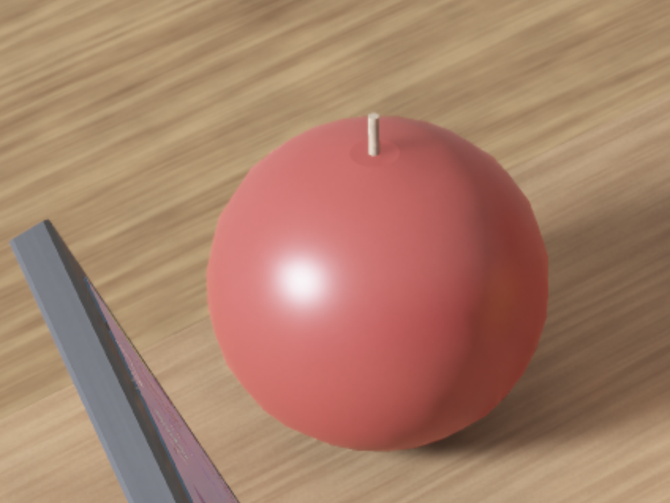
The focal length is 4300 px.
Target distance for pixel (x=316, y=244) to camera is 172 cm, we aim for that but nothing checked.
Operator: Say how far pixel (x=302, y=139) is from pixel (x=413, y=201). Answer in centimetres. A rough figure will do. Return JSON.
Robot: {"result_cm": 4}
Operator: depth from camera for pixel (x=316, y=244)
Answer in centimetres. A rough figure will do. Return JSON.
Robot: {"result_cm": 97}
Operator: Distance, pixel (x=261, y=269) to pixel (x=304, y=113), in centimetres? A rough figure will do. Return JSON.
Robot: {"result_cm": 163}
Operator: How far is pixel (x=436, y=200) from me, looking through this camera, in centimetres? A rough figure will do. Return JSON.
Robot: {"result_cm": 98}
